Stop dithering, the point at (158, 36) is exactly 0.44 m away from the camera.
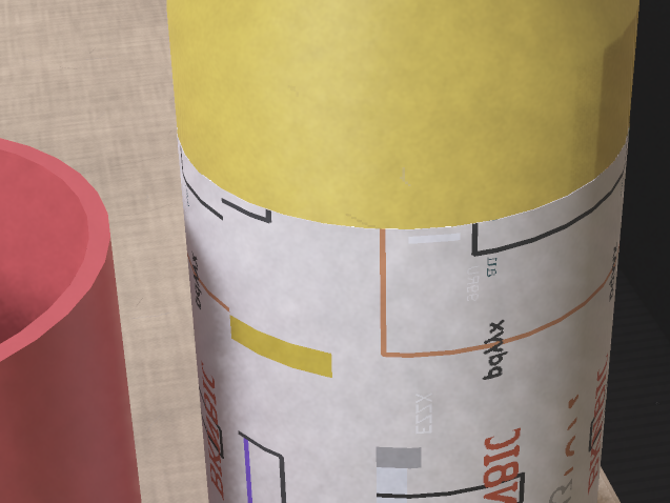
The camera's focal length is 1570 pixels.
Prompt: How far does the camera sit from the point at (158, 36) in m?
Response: 0.44

